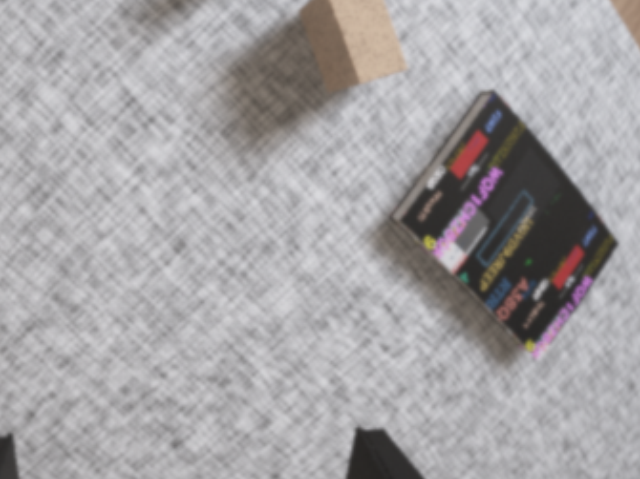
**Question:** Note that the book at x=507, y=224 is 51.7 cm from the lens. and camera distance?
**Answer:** 51.7 cm.

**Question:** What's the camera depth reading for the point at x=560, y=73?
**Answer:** Roughly 53.9 cm.

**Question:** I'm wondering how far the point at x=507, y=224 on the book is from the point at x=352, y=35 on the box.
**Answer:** Roughly 22 cm.

